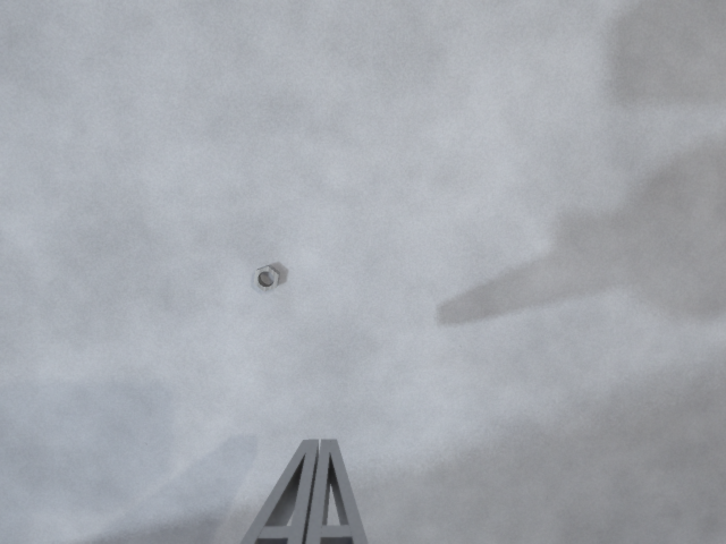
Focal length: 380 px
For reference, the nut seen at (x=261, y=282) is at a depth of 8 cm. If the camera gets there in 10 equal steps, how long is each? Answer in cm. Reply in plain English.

That would be 0.8 cm.

